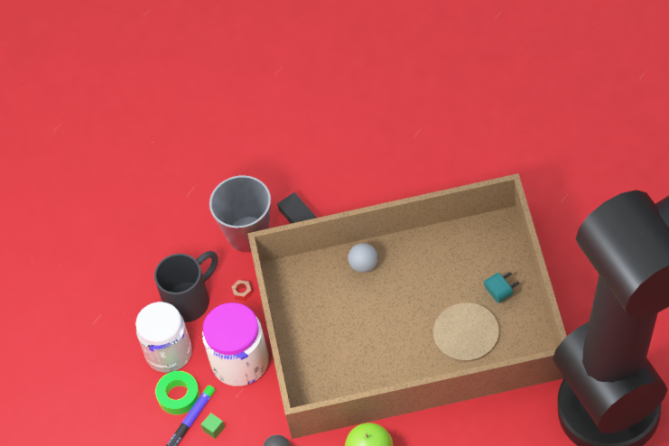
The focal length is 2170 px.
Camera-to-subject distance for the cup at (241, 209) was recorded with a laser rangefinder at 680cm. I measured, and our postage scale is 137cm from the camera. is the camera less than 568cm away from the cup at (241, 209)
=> No.
